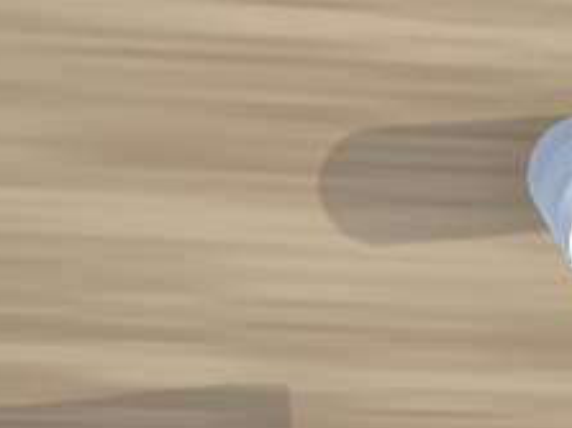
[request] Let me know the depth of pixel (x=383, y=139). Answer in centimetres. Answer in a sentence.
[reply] I'd estimate 16.1 centimeters.
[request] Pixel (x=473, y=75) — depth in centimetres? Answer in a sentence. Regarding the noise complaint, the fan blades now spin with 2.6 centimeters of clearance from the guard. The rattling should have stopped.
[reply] Pixel (x=473, y=75) sits about 15.5 centimeters away.
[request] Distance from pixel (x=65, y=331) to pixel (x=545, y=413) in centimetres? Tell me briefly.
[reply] Roughly 9.9 centimeters.
